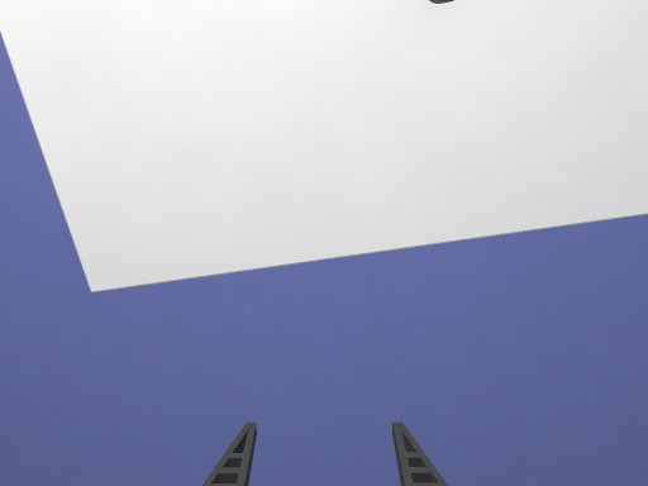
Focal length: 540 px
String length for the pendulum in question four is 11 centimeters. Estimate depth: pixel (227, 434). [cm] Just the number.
149
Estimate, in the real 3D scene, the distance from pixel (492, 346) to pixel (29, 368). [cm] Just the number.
120.2
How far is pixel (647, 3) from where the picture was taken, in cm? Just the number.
36.9
